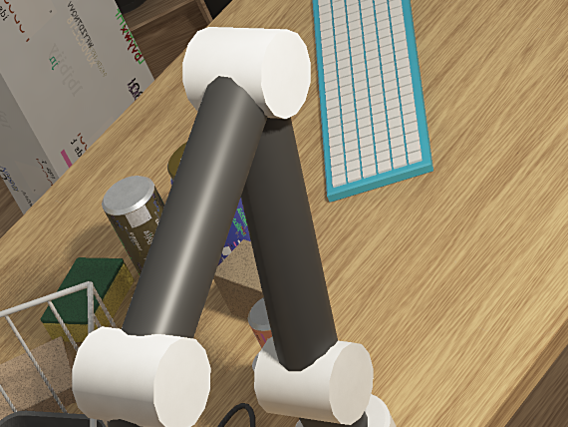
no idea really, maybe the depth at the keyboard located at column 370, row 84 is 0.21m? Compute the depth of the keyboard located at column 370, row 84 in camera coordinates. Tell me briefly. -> The keyboard located at column 370, row 84 sits 2.66m from the camera.
